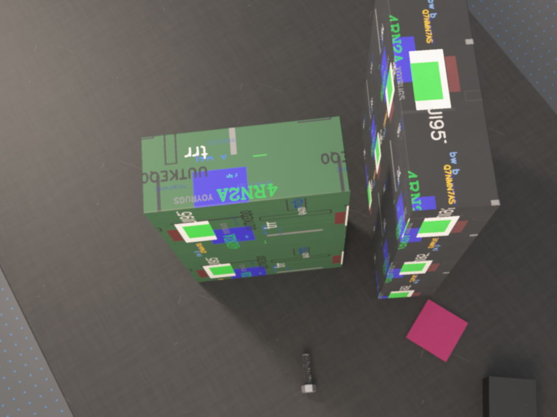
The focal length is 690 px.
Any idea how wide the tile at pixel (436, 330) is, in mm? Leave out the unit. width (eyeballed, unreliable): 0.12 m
46

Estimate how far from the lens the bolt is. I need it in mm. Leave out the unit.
696

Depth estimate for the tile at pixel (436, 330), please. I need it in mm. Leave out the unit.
713

